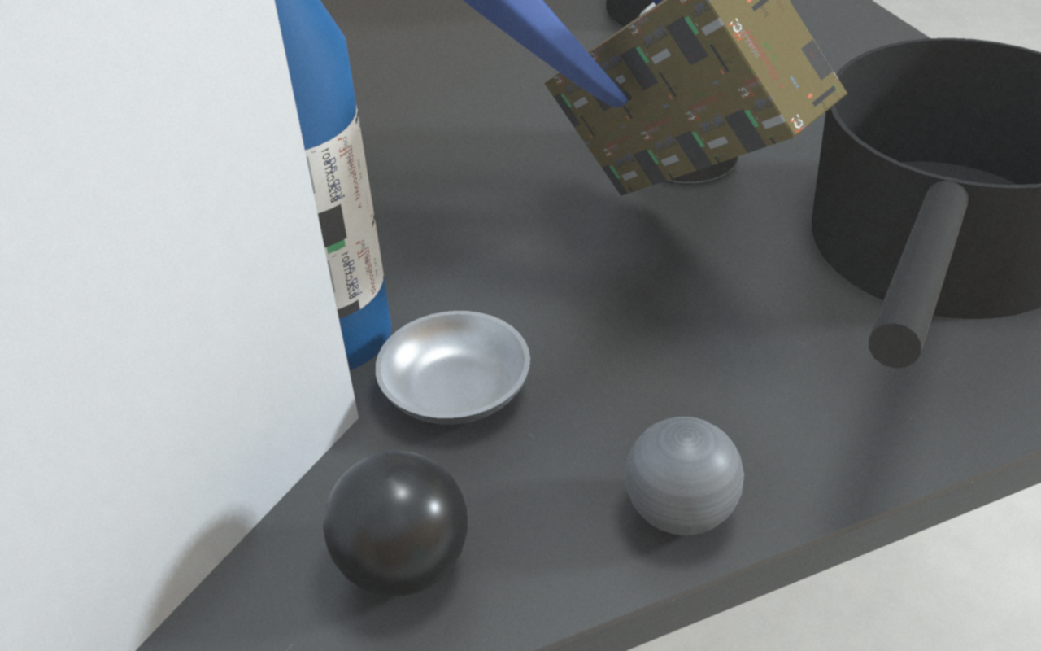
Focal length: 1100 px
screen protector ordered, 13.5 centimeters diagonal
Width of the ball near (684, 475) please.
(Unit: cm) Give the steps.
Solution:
Distance from the camera: about 51.6 cm
Endpoints: (625, 476), (743, 476)
Apparent size = 743 - 625 = 118 px
Physical size = distance from the camera * apparent size / focal length = 51.6 * 118 / 1100 = 5.5 cm
